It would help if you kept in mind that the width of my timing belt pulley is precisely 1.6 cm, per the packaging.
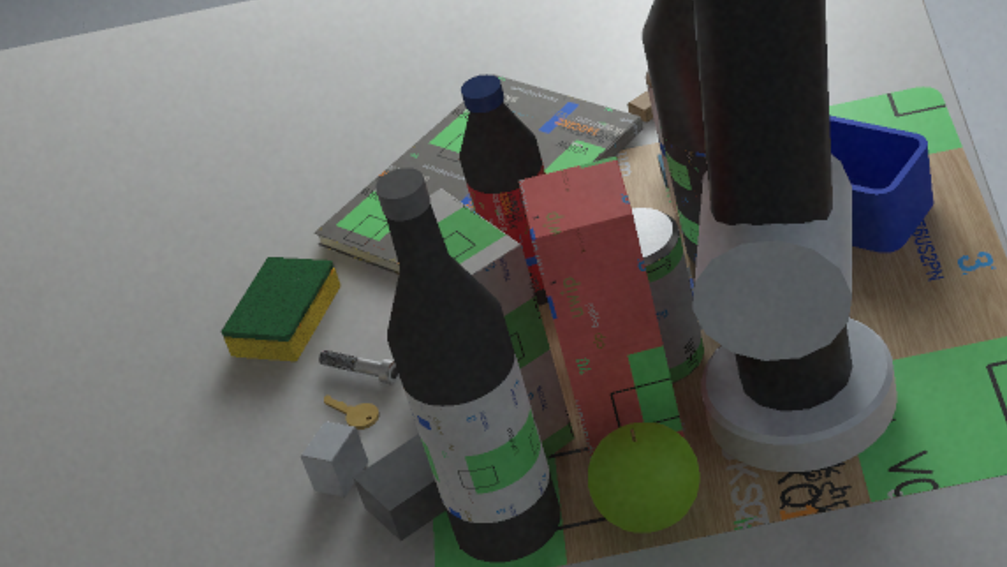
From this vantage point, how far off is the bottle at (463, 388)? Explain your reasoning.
Actual span ≈ 7.4 cm
Endpoints: (401, 380), (512, 347)
Span in pixels = √((512 − 401)² + (380 − 347)²) = 116 px
Focal length ≈ 2050 px
Depth = focal length × actual span ÷ span in pixels = 2050 × 7.4 ÷ 116 = 130.8 cm
